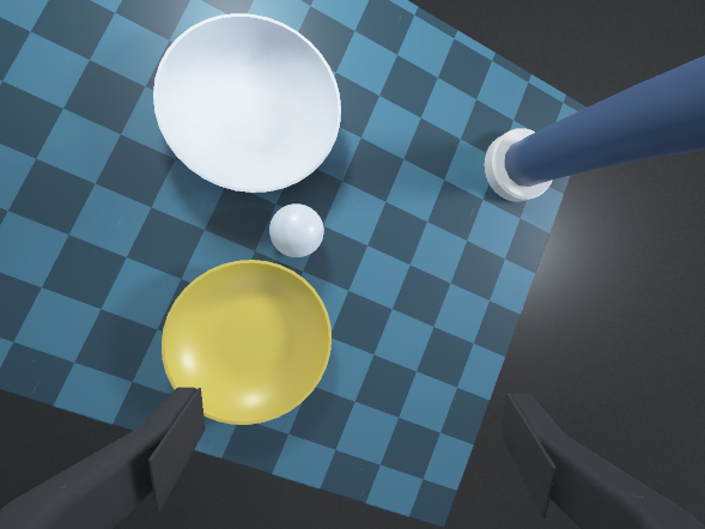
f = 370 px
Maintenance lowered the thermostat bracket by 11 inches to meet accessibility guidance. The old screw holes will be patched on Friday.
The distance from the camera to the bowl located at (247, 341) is 16 inches.
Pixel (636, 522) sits 3.3 inches from the camera.
